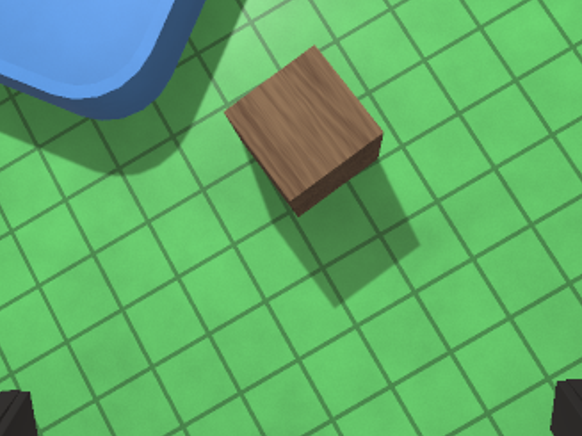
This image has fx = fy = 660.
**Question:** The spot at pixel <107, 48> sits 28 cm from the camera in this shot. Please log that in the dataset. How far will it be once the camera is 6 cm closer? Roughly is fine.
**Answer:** 22 cm

